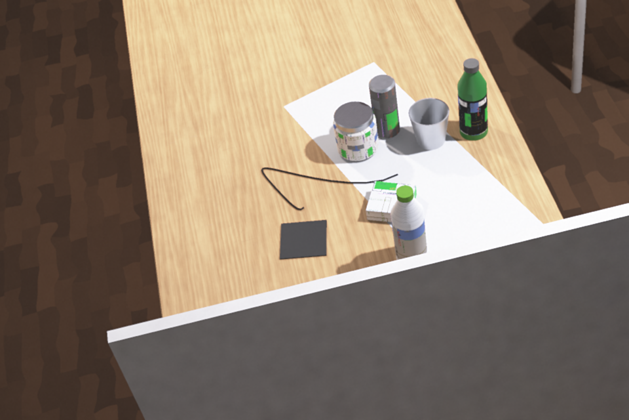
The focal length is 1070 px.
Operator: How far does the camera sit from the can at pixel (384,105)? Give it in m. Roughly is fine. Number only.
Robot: 2.1
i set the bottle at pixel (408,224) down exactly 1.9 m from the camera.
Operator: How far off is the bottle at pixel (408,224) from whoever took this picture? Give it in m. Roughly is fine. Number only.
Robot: 1.9
